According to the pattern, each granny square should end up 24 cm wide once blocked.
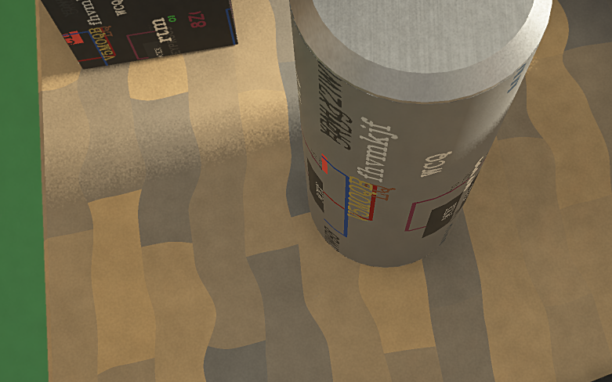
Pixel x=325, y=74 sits 15.8 cm from the camera.
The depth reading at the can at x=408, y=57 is 14.9 cm.
